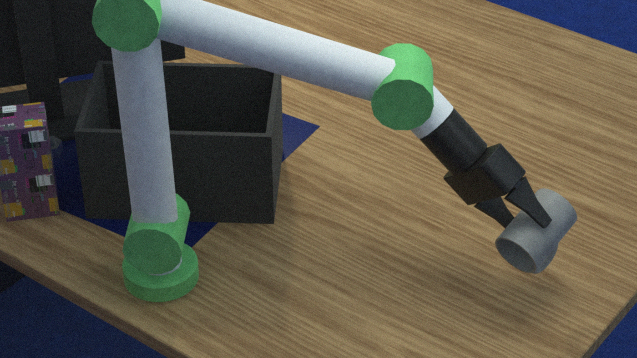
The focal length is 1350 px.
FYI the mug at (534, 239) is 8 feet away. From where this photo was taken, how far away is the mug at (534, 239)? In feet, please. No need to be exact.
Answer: 8 feet, going by the figure you gave.
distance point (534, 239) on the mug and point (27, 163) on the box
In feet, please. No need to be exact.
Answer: 3 feet
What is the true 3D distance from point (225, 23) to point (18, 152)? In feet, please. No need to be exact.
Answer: Straight line: 2 feet.
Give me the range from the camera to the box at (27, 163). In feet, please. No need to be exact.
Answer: That's 9 feet.
